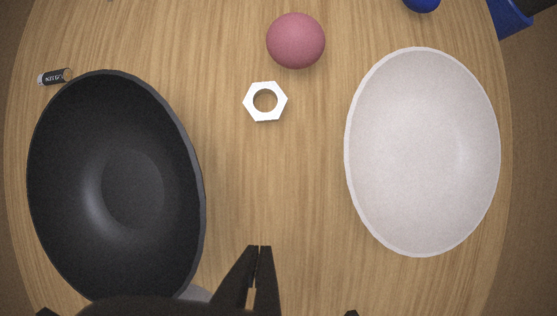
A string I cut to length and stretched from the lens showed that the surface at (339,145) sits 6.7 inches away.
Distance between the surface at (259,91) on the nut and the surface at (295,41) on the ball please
About 1.7 inches
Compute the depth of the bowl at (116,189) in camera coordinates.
About 6.3 inches
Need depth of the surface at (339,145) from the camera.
6.7 inches
